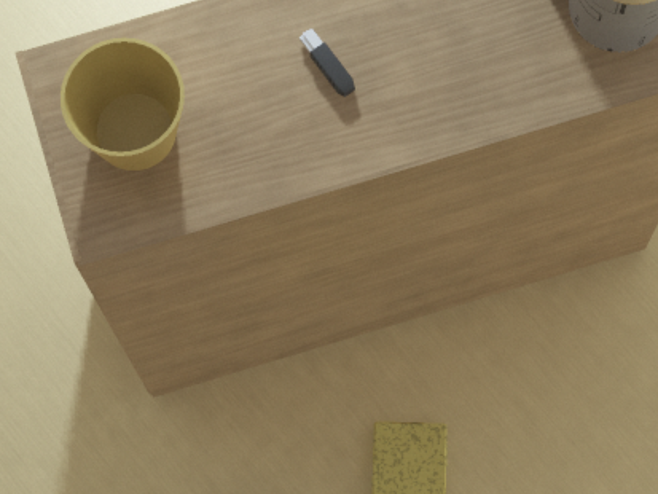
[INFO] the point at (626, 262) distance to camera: 213 centimetres.
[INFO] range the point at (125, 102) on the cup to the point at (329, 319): 46 centimetres.
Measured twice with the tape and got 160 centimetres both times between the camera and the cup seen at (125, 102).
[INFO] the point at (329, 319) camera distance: 200 centimetres.
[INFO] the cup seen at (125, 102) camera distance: 160 centimetres.
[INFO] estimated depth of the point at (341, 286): 188 centimetres.
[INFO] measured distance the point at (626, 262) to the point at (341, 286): 37 centimetres.
